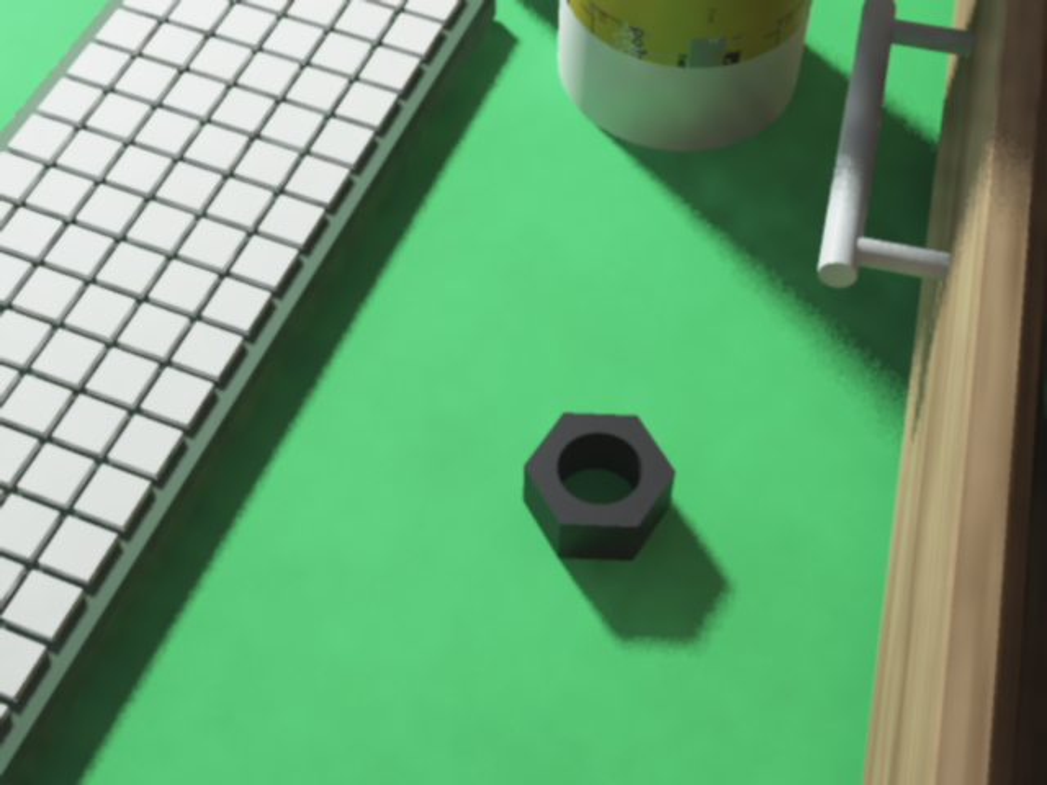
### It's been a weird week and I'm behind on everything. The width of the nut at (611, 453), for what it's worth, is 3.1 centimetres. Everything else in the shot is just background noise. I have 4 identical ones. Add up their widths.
12.4 centimetres.

